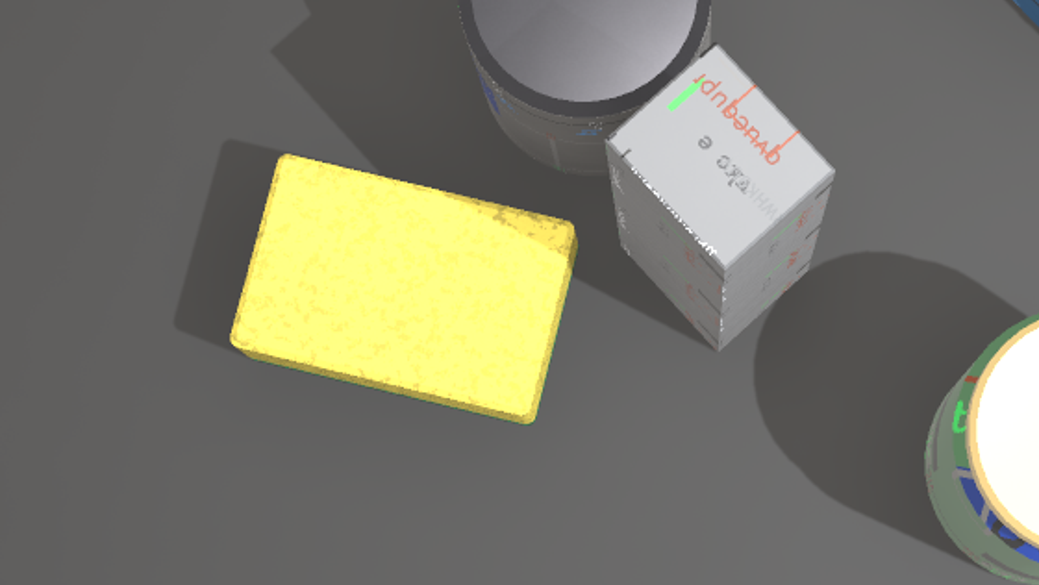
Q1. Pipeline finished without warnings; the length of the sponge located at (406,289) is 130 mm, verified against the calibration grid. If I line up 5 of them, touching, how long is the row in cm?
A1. 65 centimetres

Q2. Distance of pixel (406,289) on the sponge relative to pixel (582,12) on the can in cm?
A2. about 15.4 centimetres

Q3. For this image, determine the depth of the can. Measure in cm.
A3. about 119.4 centimetres

